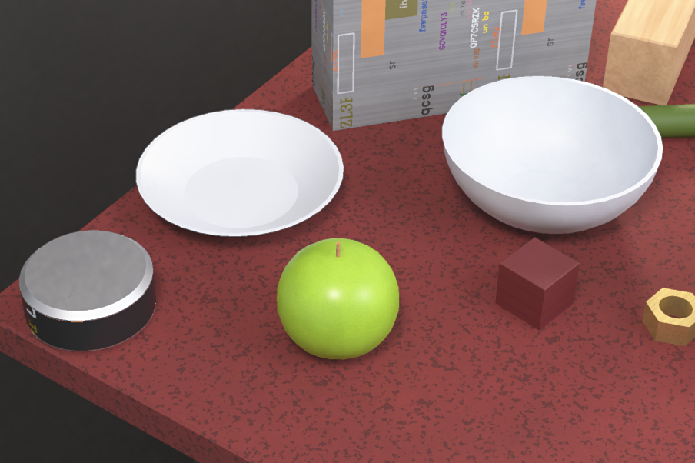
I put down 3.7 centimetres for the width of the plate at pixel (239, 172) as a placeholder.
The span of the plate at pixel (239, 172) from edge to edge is 14.6 centimetres.
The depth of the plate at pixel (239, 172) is 98.8 centimetres.
